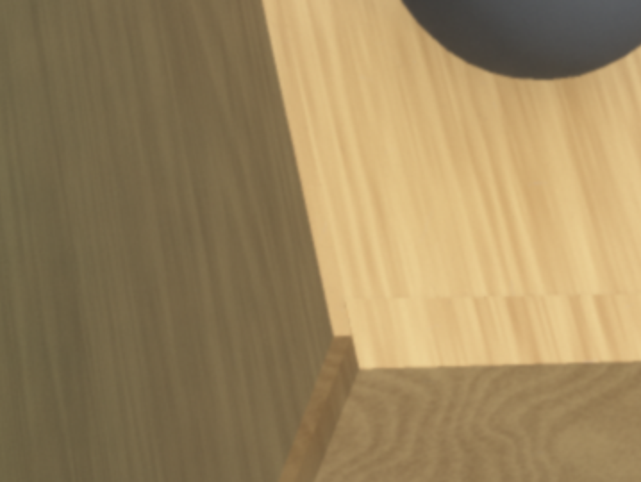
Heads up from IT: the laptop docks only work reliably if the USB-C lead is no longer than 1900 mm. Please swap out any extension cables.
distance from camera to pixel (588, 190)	514 mm
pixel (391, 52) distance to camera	525 mm
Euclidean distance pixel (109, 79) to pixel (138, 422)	98 mm
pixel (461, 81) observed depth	525 mm
